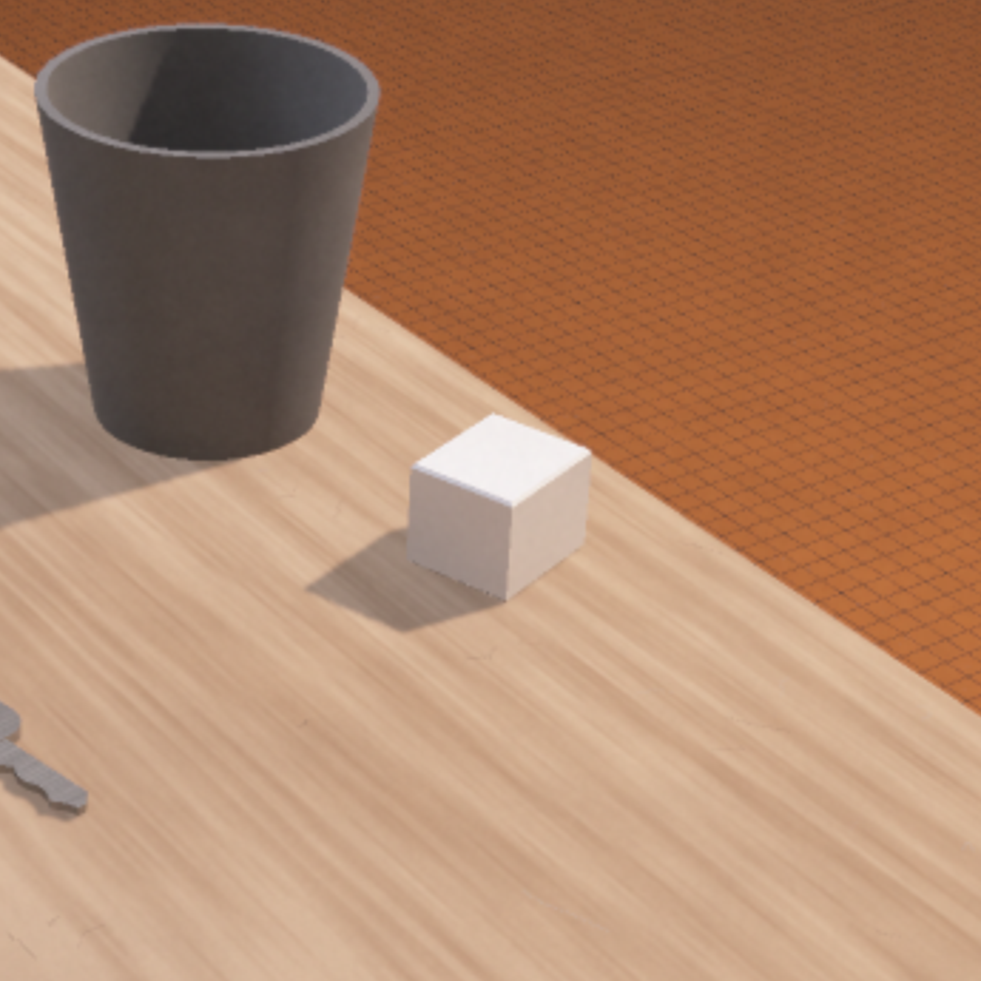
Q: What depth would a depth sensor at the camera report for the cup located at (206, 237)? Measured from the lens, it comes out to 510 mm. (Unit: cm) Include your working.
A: Depth ~ 51.0 cm (given)
Answer: 51.0 cm
